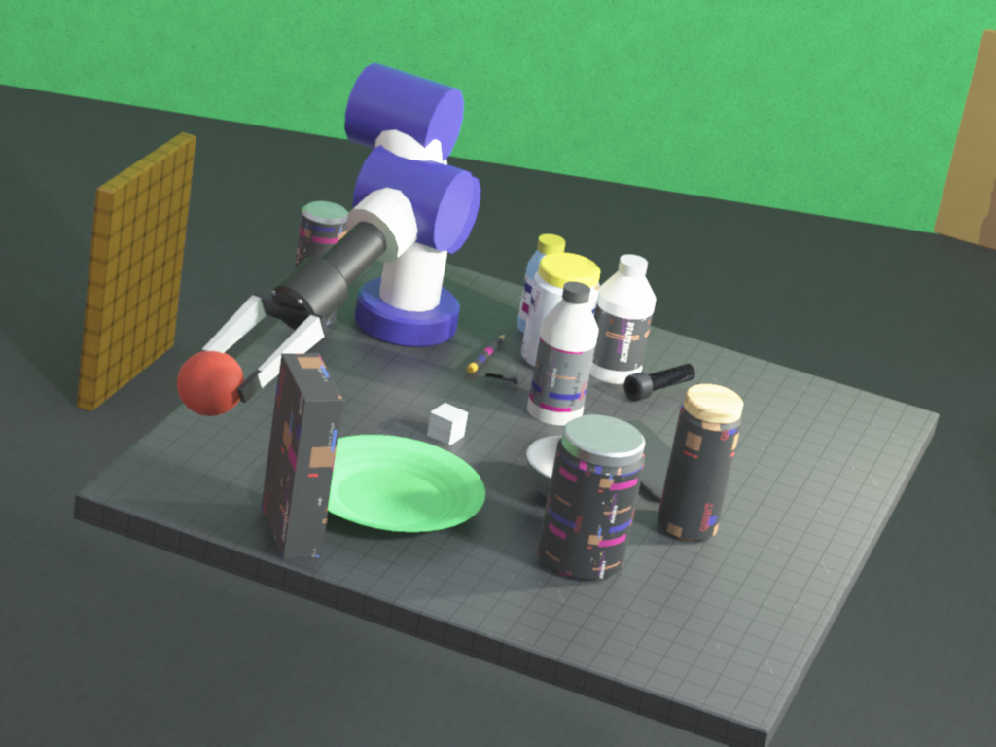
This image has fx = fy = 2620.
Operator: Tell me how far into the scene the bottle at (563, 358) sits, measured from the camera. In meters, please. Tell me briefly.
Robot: Estimated at 2.78 m.
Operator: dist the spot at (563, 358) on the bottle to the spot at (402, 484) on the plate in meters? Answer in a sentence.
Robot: They're about 0.25 m apart.
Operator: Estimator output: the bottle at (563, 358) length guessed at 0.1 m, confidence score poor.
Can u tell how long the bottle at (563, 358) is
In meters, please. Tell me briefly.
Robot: Roughly 0.16 m.
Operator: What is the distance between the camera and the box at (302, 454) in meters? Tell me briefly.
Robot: Roughly 2.44 m from the viewpoint.
